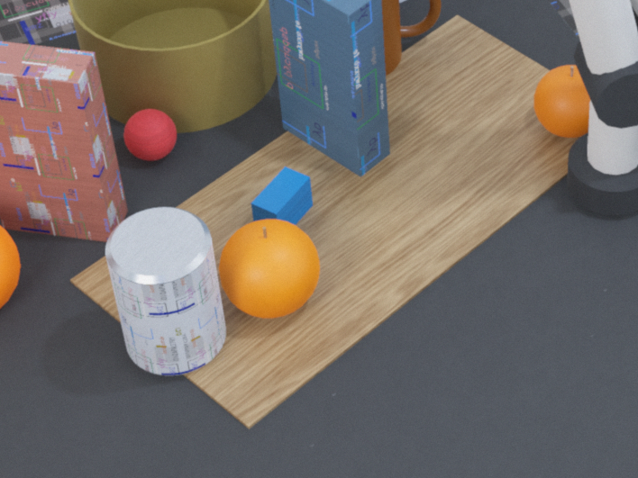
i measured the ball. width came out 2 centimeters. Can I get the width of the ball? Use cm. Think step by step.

Actual size ≈ 2.0 cm (given)
So the width is 2.0 cm.
